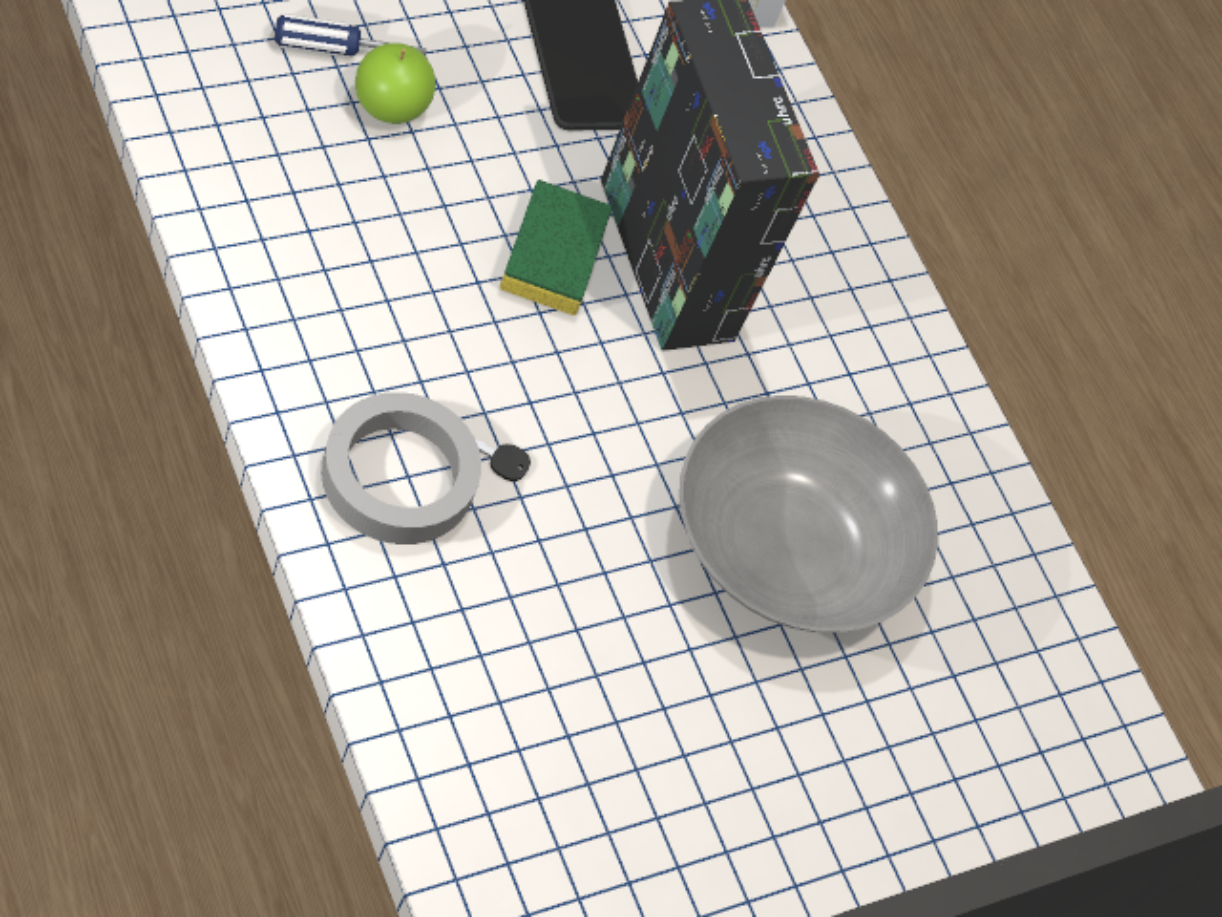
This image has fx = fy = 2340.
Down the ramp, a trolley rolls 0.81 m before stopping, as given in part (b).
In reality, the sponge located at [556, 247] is 0.06 m wide.
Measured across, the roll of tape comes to 0.1 m.
